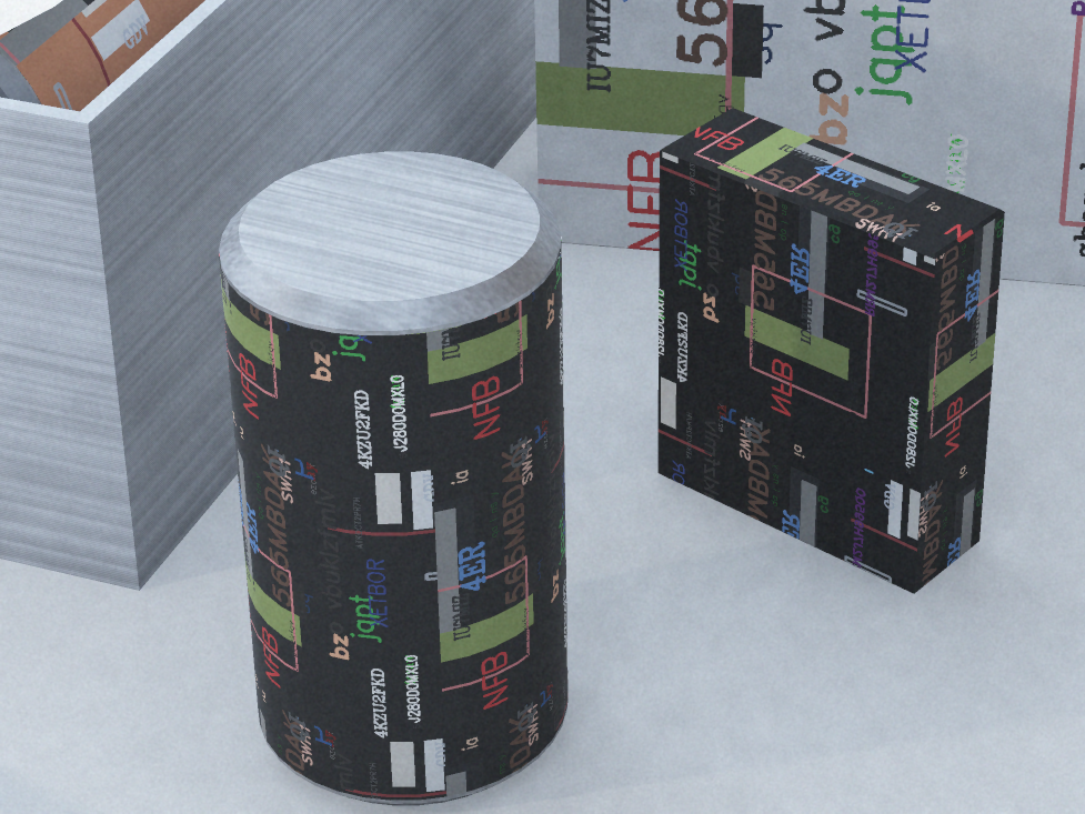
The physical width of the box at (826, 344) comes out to 8 centimeters.
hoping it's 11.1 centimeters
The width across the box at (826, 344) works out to 8 centimeters.
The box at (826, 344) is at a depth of 65.1 centimeters.
